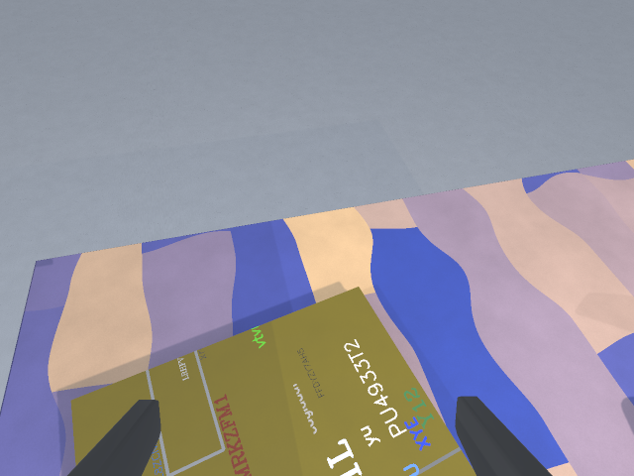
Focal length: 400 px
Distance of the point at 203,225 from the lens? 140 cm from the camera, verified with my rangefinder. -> 140 cm
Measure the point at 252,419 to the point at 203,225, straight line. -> 123.5 cm
